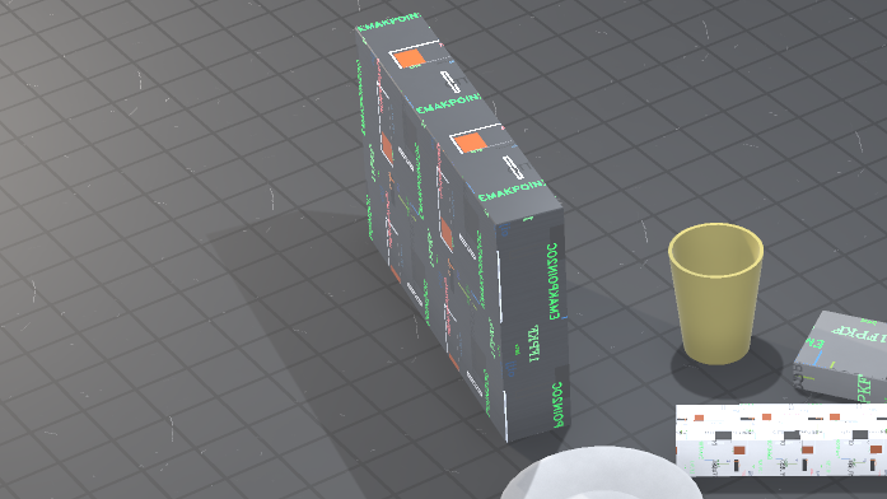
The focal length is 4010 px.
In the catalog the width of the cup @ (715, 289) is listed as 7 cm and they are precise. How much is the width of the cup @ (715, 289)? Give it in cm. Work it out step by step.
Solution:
Actual size = 7.0 cm (your figure)
So the width is 7.0 cm.
